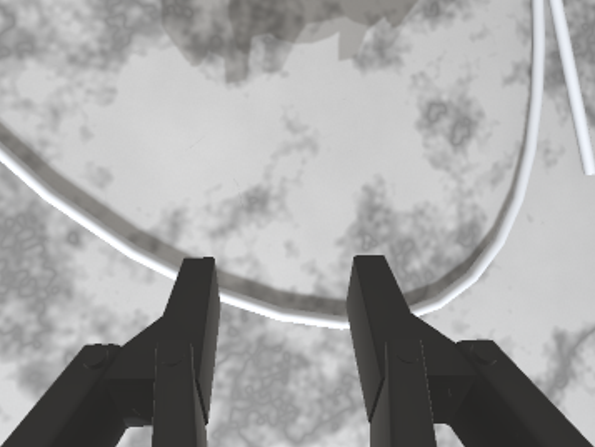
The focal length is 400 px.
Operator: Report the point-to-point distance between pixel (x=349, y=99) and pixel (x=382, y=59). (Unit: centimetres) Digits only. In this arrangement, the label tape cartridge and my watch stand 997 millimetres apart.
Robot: 2.4
